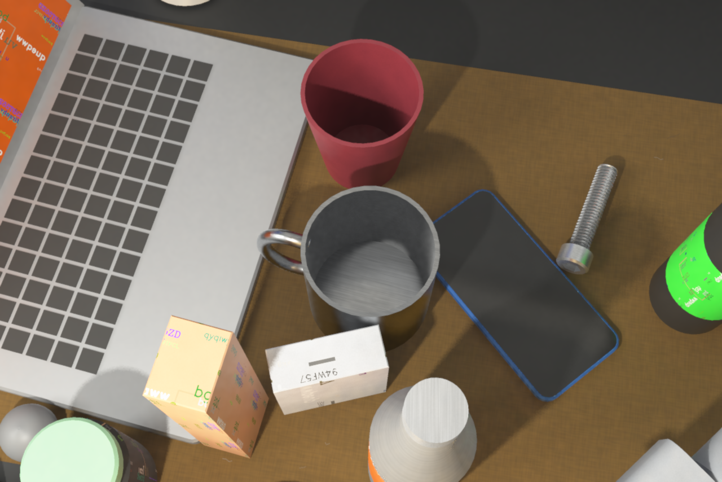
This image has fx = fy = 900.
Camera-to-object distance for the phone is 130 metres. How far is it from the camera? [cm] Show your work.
130 metres can't be right, so I'll go by the picture.
Actual size ≈ 7.7 cm
Endpoints: (476, 325), (553, 262)
Size in the image = √((553 - 476)² + (325 - 262)²) = 99 px
Depth = focal length × actual size / size in the image = 900 × 7.7 / 99 = 70.0 cm
